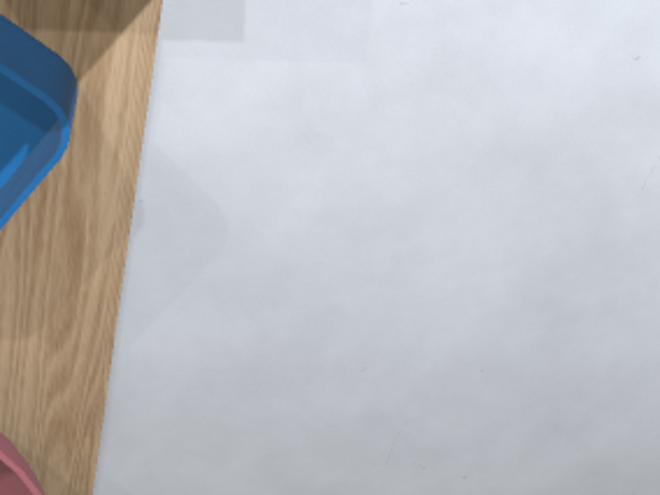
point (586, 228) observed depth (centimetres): 46.9
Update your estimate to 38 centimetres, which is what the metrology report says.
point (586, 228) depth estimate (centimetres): 38
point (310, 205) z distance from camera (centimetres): 35.9
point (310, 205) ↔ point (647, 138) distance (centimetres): 12.4
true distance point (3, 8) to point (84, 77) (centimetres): 3.2
